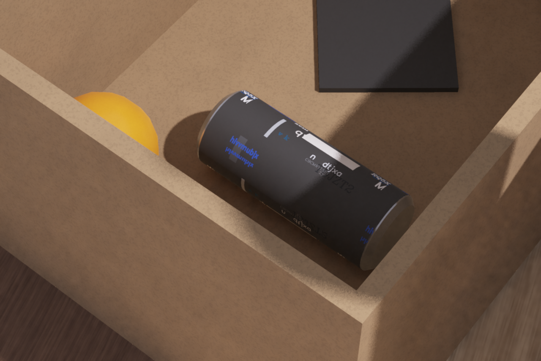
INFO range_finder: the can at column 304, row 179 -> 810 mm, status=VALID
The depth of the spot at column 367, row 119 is 893 mm.
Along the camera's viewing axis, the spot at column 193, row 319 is 710 mm out.
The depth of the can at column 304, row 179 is 810 mm.
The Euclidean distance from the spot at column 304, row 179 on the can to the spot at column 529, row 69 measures 200 mm.
